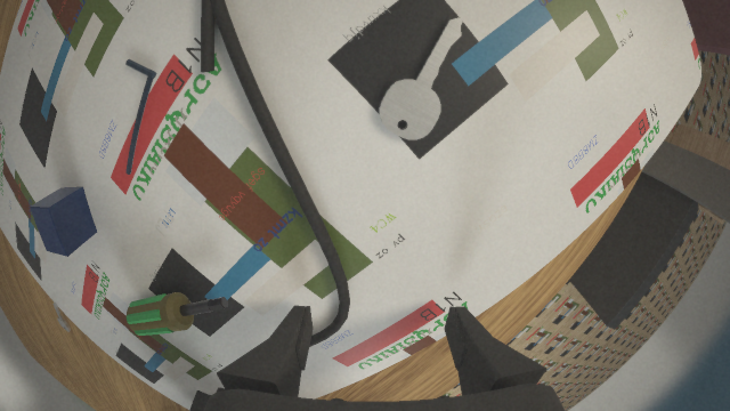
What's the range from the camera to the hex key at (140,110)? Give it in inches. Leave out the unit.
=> 3.8
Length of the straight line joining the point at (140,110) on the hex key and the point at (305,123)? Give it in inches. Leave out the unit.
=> 3.2
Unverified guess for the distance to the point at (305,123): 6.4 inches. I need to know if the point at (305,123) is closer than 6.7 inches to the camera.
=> yes
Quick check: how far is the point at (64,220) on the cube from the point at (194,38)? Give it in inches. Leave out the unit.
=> 5.2
